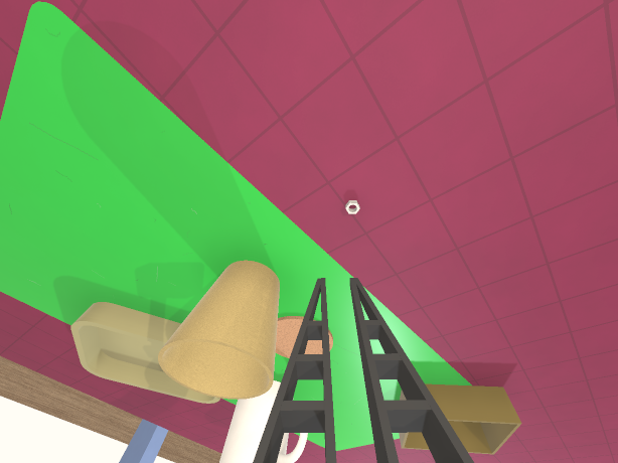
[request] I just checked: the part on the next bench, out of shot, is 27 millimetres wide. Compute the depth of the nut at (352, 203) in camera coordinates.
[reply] ~190 millimetres
